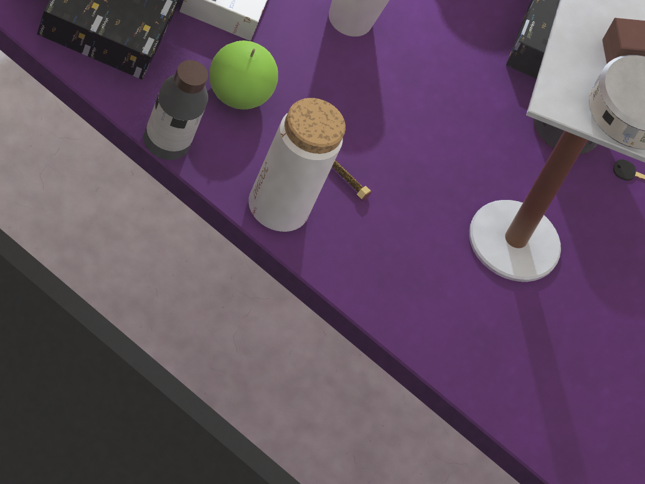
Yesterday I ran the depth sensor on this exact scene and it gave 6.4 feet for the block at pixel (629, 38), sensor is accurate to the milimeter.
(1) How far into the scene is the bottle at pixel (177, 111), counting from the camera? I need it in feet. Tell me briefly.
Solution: 6.8 feet from the camera.
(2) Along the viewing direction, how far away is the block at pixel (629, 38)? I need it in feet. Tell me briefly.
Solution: 6.4 feet, as you mentioned.
